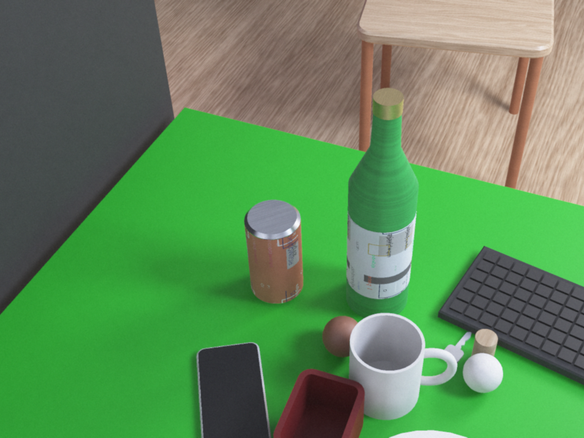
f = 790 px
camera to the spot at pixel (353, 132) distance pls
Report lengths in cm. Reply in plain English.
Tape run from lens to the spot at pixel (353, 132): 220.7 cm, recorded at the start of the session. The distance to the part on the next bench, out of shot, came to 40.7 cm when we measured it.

I'll go with the given 220.7 cm.

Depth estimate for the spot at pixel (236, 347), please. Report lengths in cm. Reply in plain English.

Depth: 89.7 cm.

